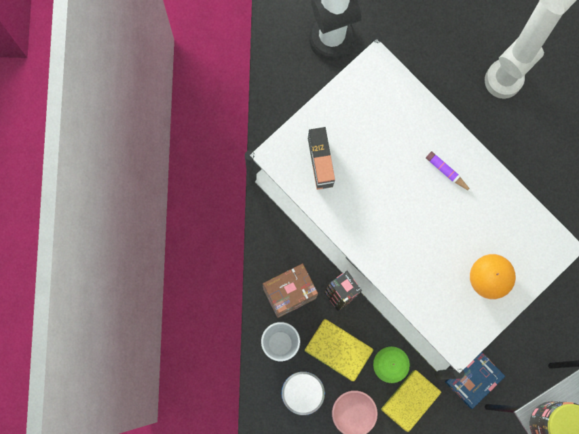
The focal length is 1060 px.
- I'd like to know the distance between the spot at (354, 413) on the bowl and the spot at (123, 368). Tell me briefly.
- I'd say 0.52 m.
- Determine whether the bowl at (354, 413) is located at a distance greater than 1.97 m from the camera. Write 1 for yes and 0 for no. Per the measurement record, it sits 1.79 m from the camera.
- 0
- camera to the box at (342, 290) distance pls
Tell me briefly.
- 1.65 m from the camera.
